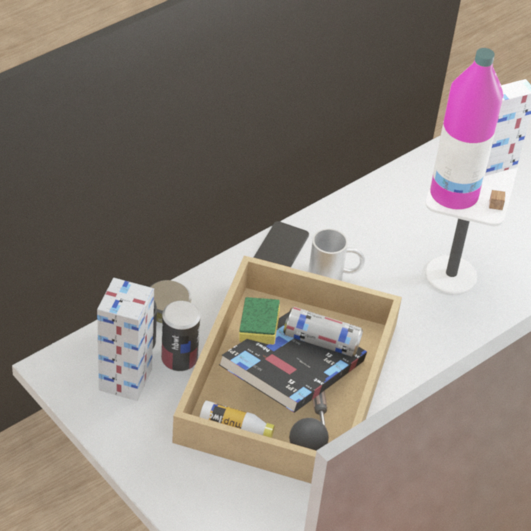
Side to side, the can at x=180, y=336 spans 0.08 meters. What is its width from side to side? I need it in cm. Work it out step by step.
Actual span = 8.0 cm (given)
No estimate is needed, so the answer is 8.0 cm.
